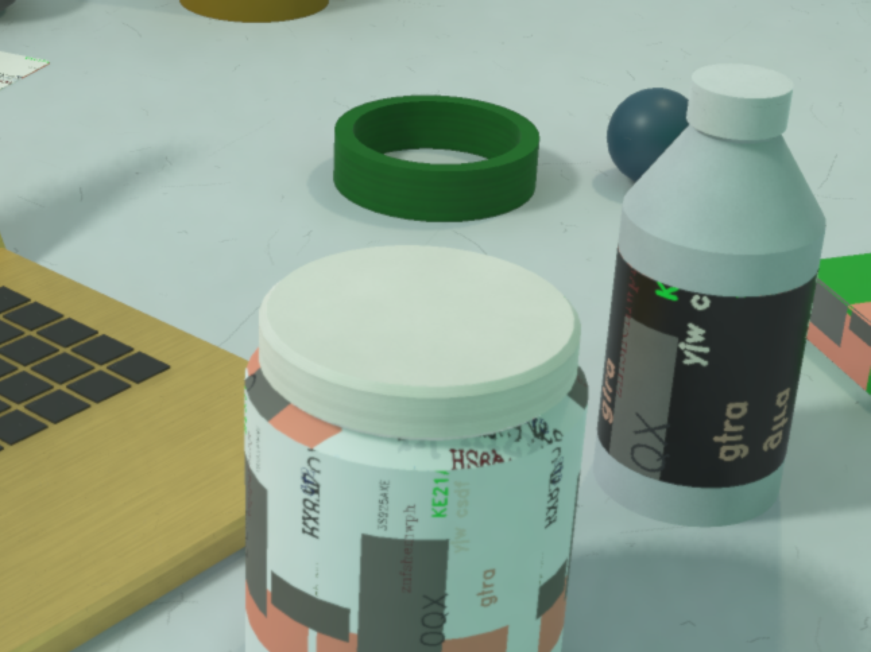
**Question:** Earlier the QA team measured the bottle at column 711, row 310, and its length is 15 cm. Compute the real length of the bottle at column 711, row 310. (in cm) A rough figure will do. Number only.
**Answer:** 15

